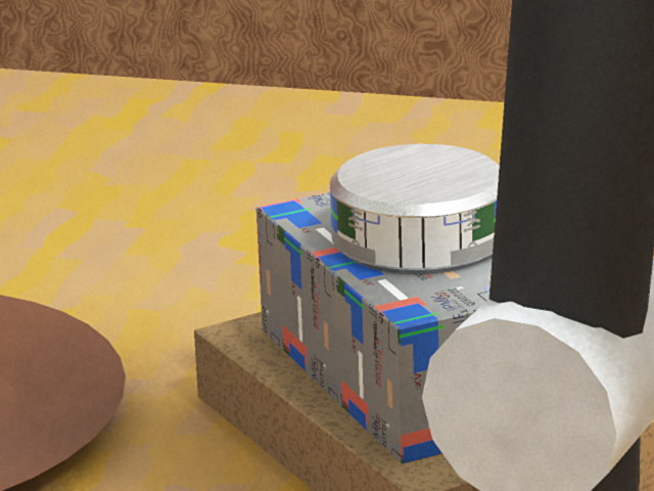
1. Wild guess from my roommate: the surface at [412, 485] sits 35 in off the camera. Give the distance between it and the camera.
Maybe 43.8 in.
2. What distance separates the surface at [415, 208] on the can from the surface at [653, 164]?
Straight line: 9.2 in.
